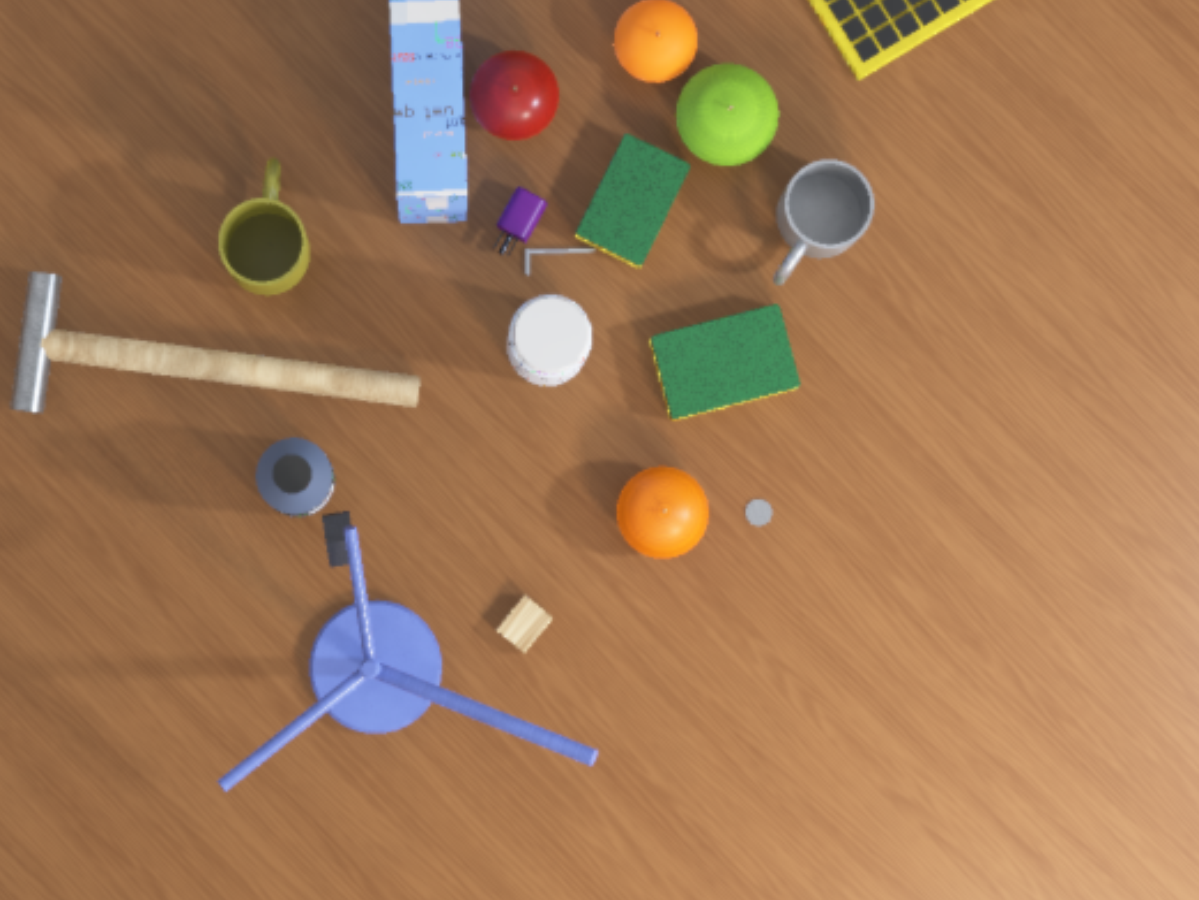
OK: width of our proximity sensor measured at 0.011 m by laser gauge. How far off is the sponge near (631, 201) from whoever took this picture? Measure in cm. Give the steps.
Real size ≈ 5.7 cm
Endpoints: (599, 184), (663, 216)
Size in pixels = √((663 − 599)² + (216 − 184)²) = 72 px
Focal length ≈ 4170 px
Distance from the camera = focal length × real size ÷ size in pixels = 4170 × 5.7 ÷ 72 = 330.1 cm
